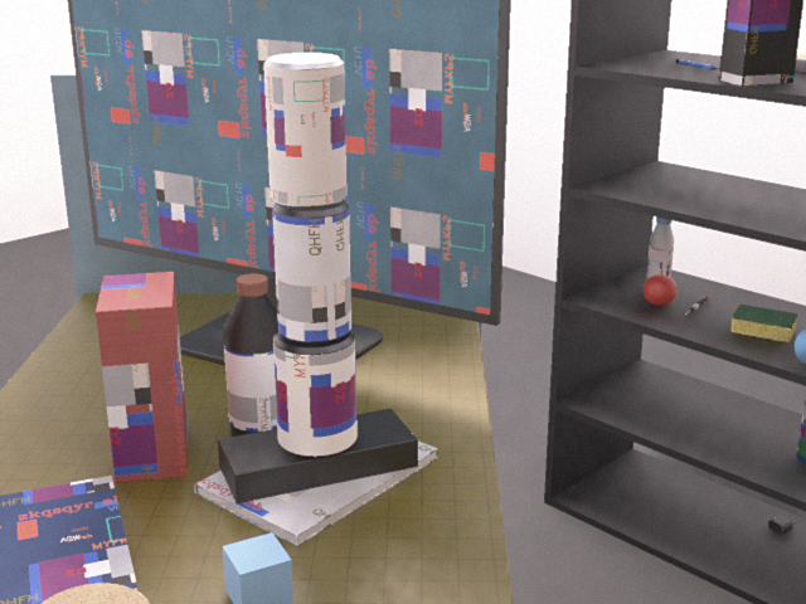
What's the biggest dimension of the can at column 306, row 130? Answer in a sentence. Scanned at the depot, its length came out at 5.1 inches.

The overall length of the can at column 306, row 130 works out to 5.1 inches.

